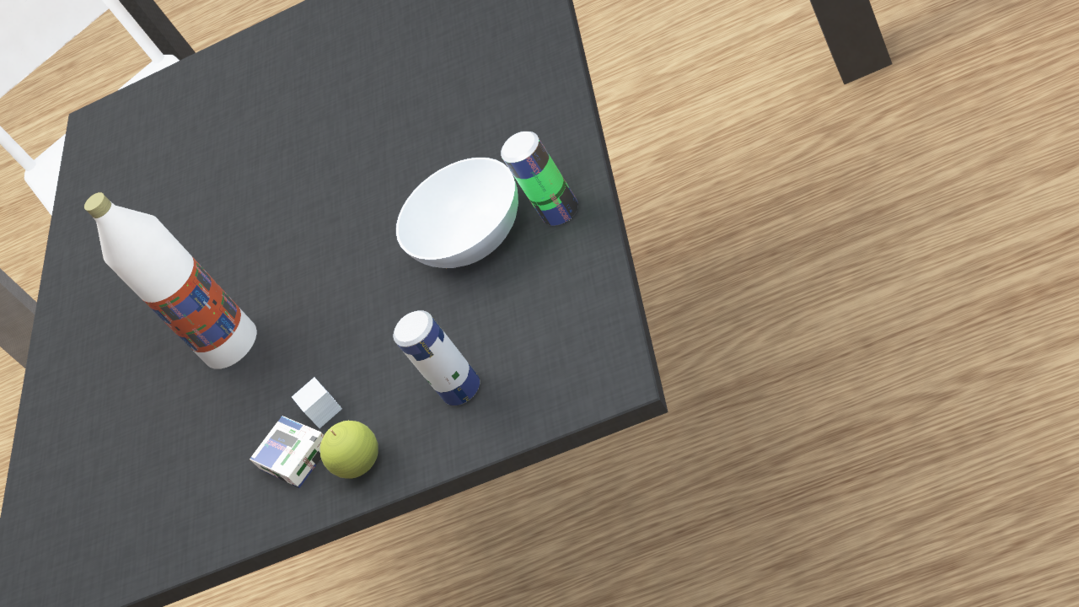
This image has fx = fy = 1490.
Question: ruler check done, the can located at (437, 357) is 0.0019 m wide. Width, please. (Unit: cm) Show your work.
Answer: 0.0019 m can't be right, so I'll go by the picture.
Distance from the camera ≈ 178.9 cm
Edges: (420, 371), (453, 344)
Apparent size = sqrt((453 - 420)^2 + (371 - 344)^2) = 43 px
Physical size = distance from the camera * apparent size / focal length = 178.9 * 43 / 1490 = 5.2 cm
